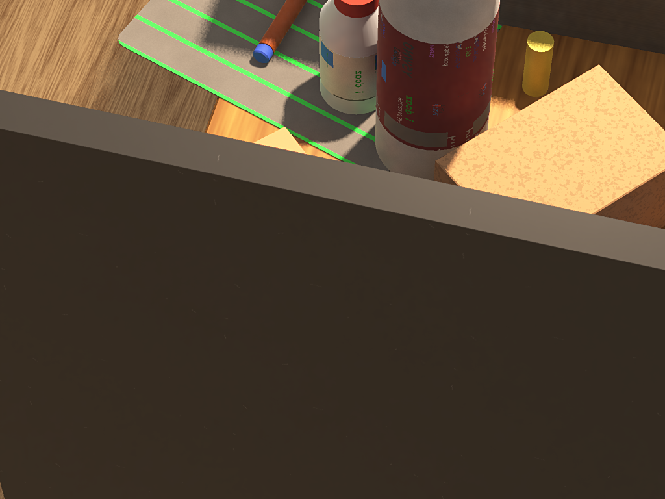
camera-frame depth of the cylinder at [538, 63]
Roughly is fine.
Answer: 60 in
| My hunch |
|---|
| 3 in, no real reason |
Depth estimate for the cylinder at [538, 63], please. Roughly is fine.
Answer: 60 in
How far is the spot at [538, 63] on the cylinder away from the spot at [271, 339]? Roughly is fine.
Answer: 21 in
